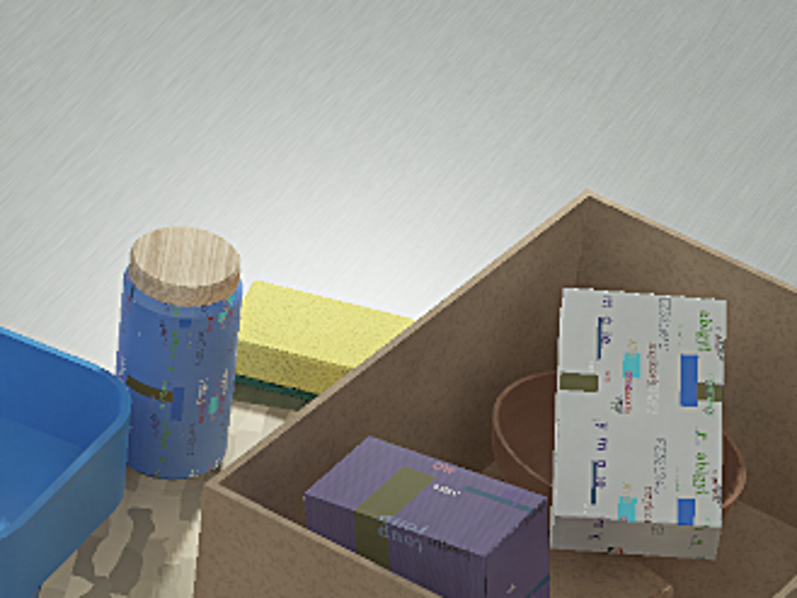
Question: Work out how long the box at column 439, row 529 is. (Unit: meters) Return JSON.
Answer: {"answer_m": 0.13}

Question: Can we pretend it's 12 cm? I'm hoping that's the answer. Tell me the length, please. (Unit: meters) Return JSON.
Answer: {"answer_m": 0.13}

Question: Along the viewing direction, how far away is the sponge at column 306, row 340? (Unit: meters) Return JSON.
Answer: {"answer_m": 2.91}

